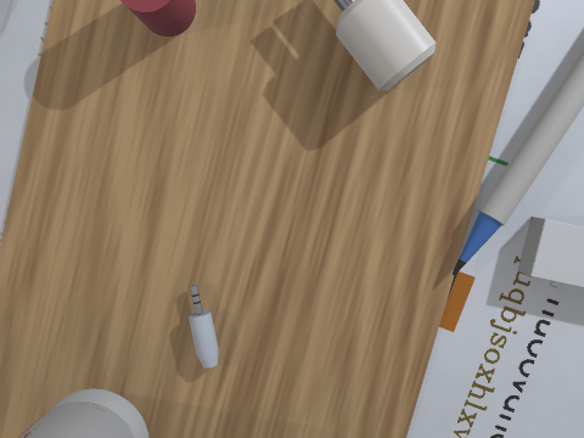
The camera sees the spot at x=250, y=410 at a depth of 25.3 cm.
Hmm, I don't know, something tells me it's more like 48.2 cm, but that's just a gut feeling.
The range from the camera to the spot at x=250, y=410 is 25.3 cm.
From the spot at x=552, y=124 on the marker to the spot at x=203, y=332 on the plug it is 17.7 cm.
